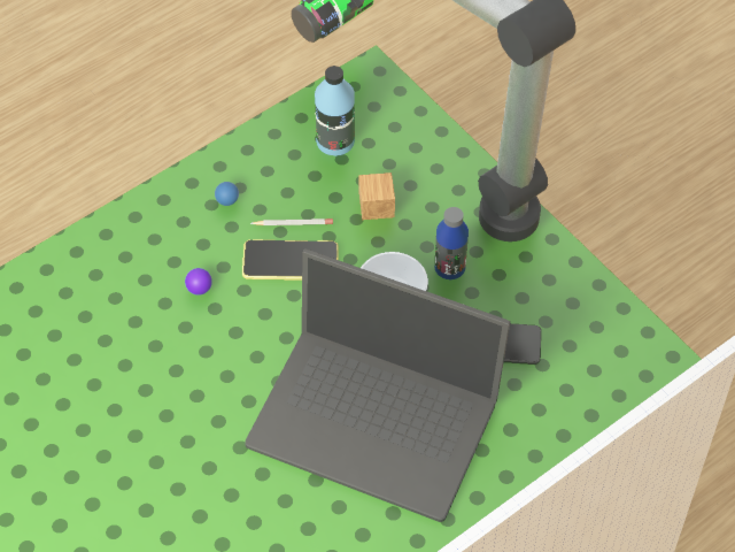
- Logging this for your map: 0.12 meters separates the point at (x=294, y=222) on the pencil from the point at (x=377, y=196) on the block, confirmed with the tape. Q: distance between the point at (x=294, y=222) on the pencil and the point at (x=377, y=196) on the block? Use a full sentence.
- The 3D distance between the point at (x=294, y=222) on the pencil and the point at (x=377, y=196) on the block comes to 0.12 meters.
